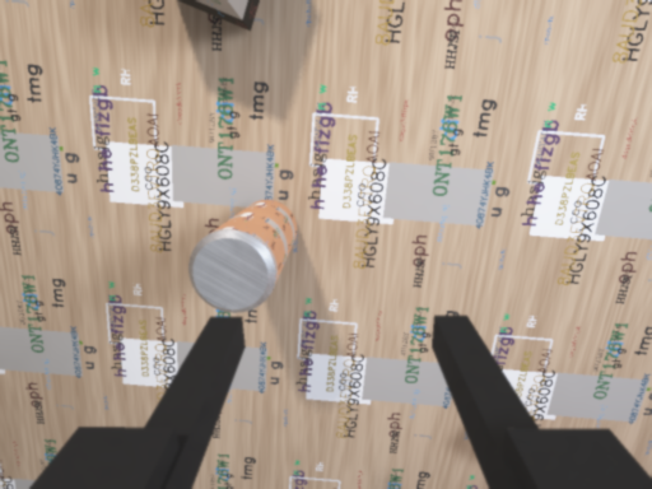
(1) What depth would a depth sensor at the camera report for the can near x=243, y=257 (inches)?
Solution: 8.7 inches
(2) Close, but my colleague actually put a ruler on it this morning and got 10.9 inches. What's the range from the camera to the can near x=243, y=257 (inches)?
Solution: 10.9 inches
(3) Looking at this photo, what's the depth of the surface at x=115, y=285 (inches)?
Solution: 18.4 inches
